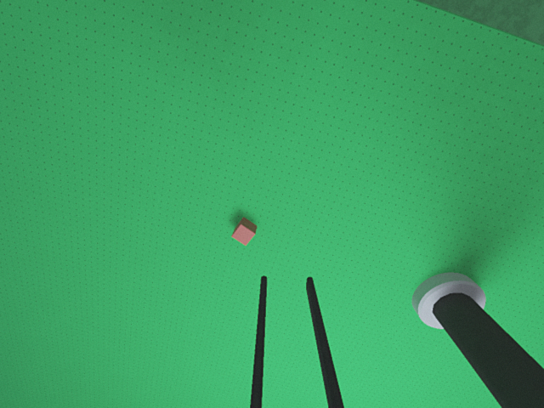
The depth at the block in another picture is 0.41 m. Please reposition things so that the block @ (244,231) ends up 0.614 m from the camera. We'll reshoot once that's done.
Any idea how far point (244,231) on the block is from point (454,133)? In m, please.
0.267
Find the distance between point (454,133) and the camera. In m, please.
0.251
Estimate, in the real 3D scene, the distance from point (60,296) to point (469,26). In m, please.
0.648
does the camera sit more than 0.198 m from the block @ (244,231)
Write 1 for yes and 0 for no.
1
